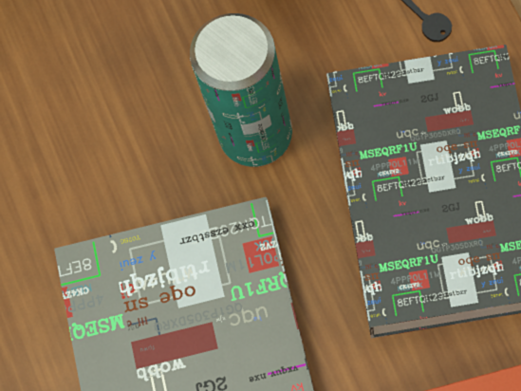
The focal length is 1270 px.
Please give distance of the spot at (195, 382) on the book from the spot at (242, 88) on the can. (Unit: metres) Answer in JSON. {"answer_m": 0.2}
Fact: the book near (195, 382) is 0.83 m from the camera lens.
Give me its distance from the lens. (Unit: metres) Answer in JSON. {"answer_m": 0.83}
